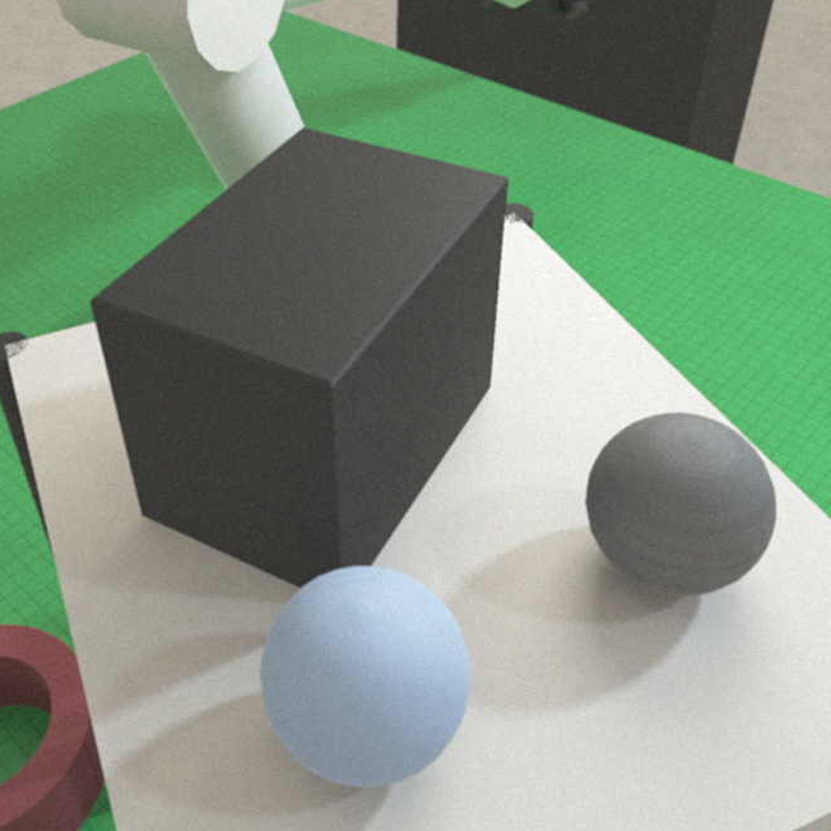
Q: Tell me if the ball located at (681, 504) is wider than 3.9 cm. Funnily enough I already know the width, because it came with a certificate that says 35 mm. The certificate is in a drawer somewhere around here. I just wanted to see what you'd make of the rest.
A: No.
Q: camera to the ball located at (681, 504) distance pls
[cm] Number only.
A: 18.4
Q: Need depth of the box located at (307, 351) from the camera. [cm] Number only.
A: 17.3
